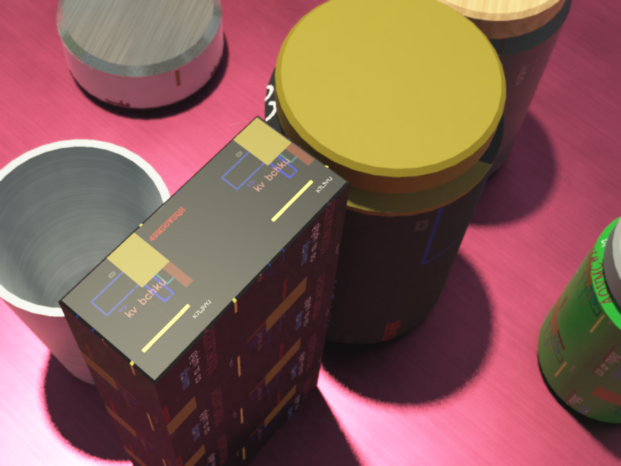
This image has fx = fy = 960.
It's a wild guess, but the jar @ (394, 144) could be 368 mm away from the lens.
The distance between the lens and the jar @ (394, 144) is 323 mm.
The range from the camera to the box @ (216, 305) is 259 mm.
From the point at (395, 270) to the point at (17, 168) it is 150 mm.
